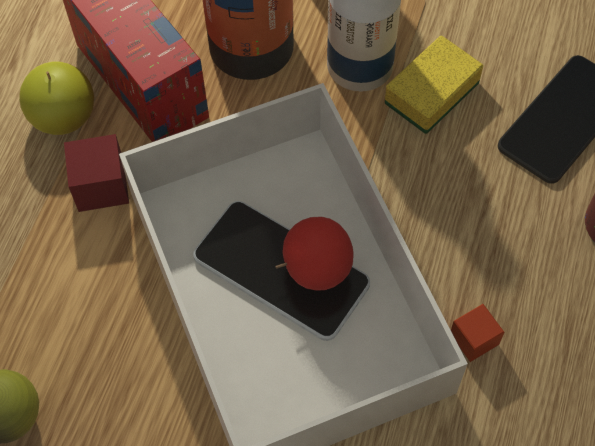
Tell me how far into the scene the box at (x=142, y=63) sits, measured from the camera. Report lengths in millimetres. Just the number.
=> 987
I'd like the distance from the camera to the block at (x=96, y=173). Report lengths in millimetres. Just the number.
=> 991
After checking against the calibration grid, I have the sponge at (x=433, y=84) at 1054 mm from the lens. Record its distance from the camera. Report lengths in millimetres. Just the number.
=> 1054
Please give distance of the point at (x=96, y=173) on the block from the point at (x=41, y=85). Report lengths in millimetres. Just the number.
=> 106
